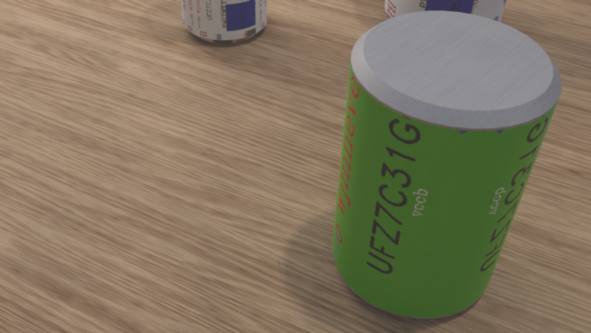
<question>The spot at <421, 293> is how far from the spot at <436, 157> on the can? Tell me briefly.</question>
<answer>Approximately 7.2 cm.</answer>
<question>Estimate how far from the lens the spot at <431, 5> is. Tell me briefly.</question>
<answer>About 41.8 cm from the camera.</answer>
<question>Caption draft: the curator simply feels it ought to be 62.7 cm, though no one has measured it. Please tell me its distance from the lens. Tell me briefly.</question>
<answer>Its depth is about 41.8 cm.</answer>
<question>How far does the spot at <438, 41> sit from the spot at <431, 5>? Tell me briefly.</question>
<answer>20.8 cm</answer>
